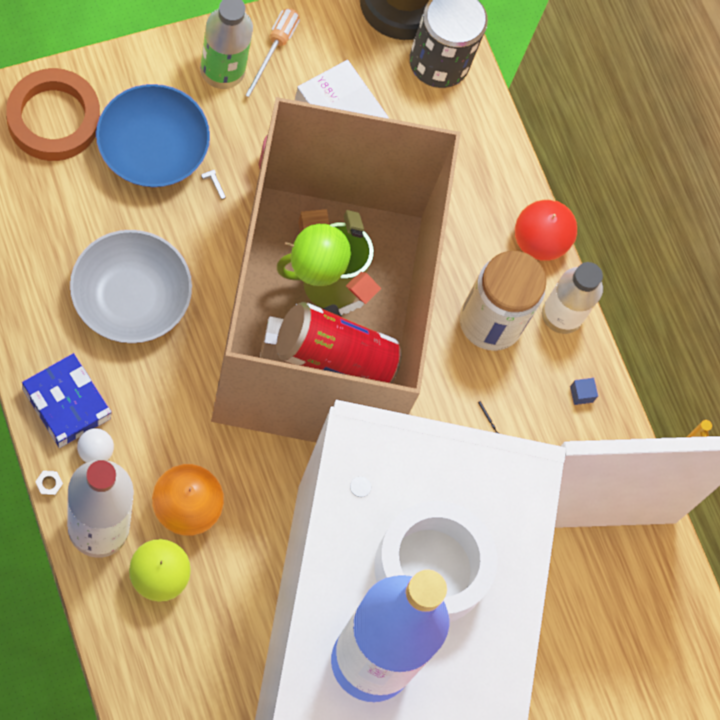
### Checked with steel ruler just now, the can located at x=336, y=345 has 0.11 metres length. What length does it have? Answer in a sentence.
The overall length of the can located at x=336, y=345 works out to 0.11 metres.

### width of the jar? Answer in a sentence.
The span of the jar from edge to edge is 0.06 metres.

